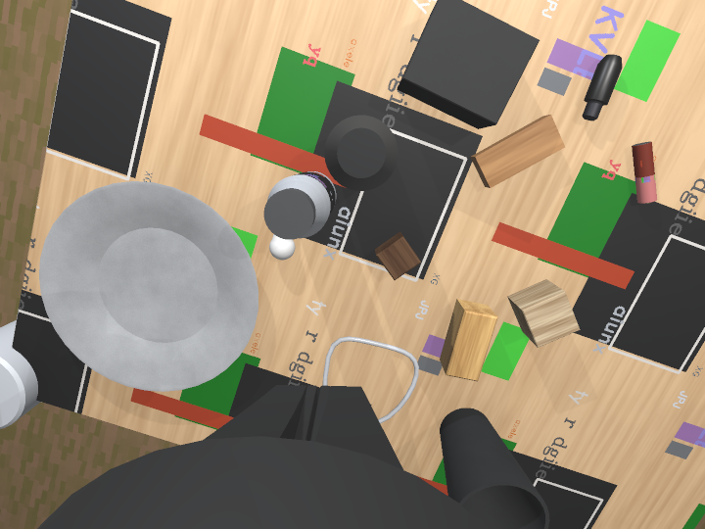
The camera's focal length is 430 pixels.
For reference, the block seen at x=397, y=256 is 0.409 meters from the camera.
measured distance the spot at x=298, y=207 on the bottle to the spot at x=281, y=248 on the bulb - 0.137 meters
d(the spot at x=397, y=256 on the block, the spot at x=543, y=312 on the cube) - 0.149 meters
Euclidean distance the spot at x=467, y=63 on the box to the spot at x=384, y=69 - 0.086 meters
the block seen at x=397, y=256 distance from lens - 0.409 meters
